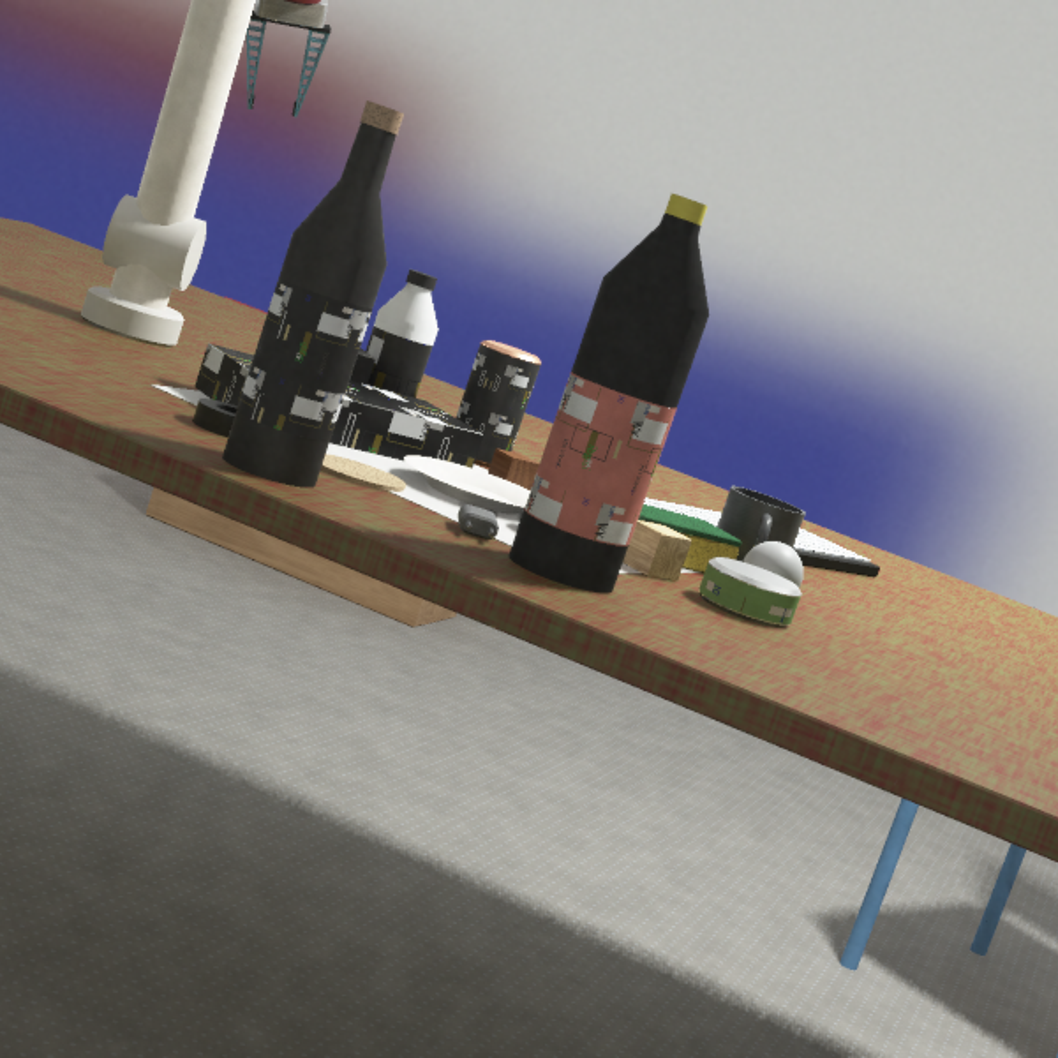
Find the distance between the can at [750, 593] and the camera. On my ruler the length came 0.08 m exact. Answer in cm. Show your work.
Actual span = 8.0 cm (from the question)
Opposite edges: (705, 577), (795, 607)
Span in pixels = √((795 − 705)² + (607 − 577)²) = 95 px
Focal length ≈ 1840 px
Distance from the camera = focal length × actual span ÷ span in pixels = 1840 × 8.0 ÷ 95 = 154.9 cm
